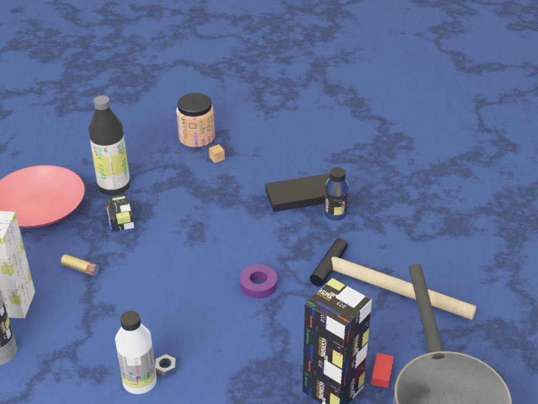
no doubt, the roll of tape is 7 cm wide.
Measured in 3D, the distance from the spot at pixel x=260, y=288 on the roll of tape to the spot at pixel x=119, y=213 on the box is 35 cm.
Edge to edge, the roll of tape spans 7 cm.
